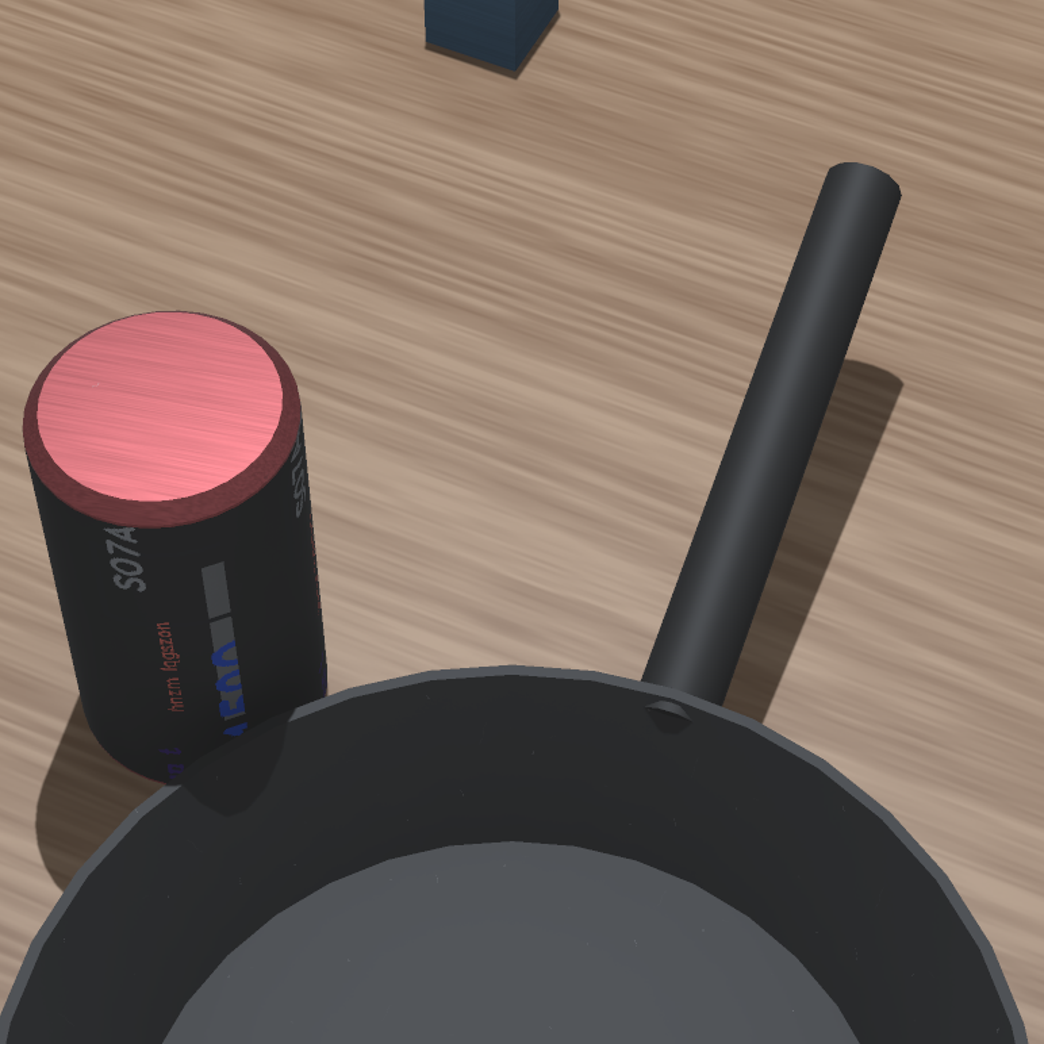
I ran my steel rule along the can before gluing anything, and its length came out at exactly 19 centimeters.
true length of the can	19 centimeters
